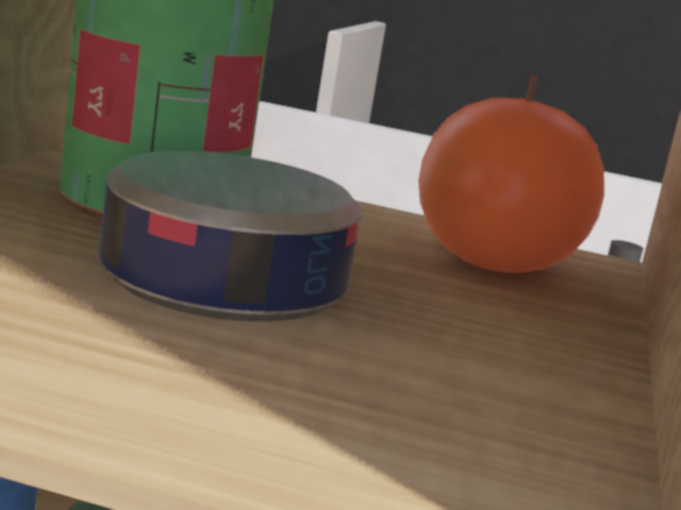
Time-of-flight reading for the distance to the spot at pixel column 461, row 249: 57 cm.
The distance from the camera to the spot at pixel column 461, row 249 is 57 cm.
